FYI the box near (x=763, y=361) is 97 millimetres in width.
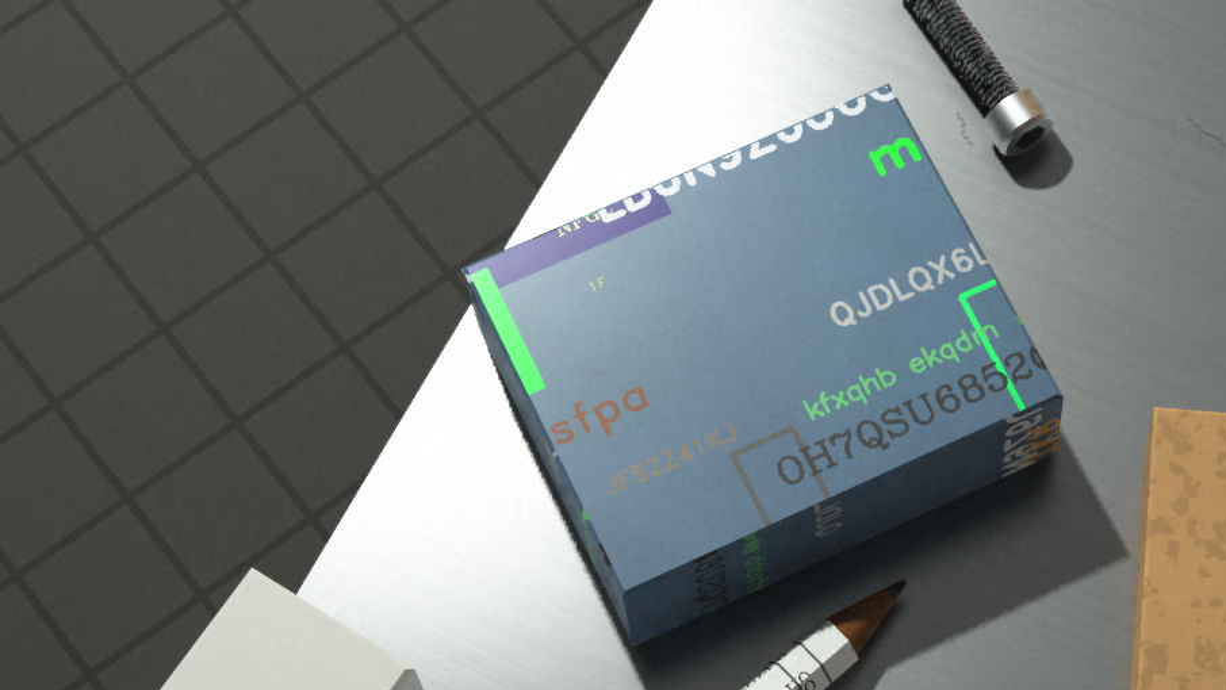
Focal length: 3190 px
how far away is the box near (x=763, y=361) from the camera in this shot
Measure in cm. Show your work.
True size = 9.7 cm (from the question)
Endpoints: (543, 459), (985, 257)
Apparent size = √((985 − 543)² + (459 − 257)²) = 486 px
Depth = focal length × true size / apparent size = 3190 × 9.7 / 486 = 63.7 cm
